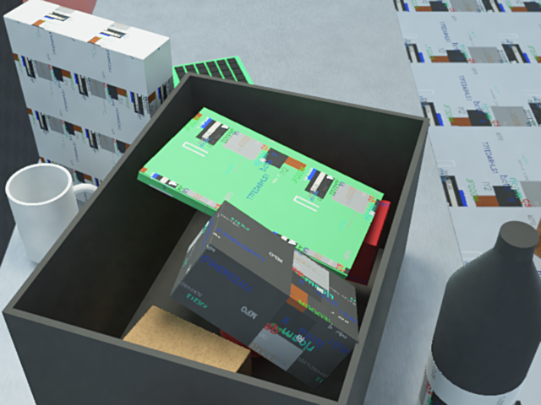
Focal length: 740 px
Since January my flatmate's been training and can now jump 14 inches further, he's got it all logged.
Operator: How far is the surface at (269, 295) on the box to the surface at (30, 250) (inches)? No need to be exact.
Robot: around 19 inches
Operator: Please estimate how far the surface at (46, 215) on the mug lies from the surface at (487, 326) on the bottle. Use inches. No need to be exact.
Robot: around 22 inches
